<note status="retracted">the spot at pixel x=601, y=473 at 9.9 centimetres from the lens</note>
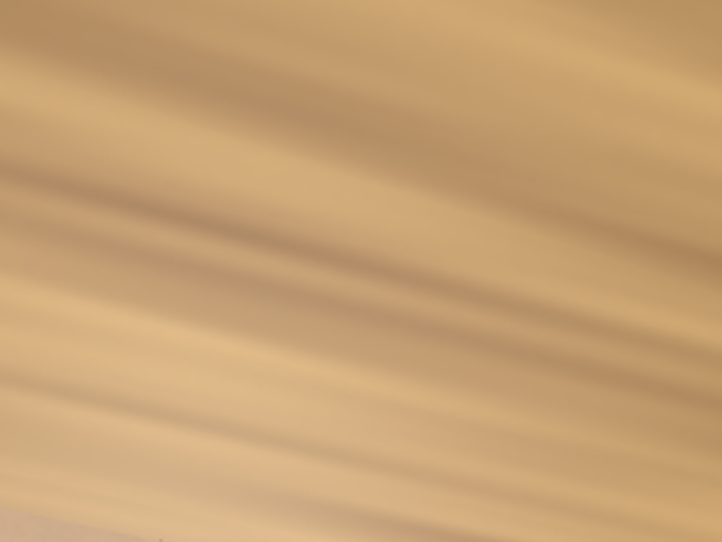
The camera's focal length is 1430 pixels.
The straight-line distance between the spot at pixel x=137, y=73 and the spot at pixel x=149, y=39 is 0.2 centimetres.
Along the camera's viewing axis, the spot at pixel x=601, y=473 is 8.1 centimetres out.
